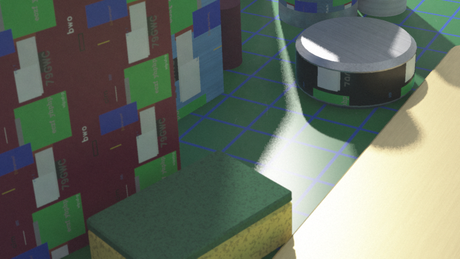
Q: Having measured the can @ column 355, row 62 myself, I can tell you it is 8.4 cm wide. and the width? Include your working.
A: Actual size ≈ 8.4 cm (as stated)
Answer: 8.4 cm
